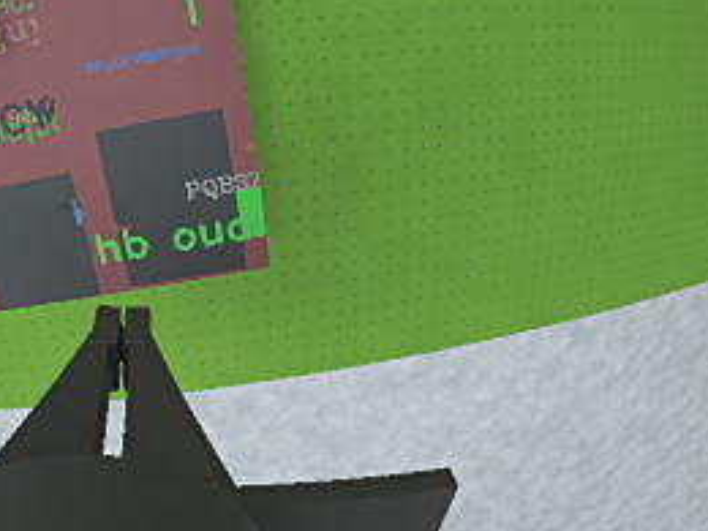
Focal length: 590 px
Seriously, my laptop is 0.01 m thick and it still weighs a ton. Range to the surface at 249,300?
around 0.27 m
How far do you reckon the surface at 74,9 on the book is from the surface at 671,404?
around 2.04 m
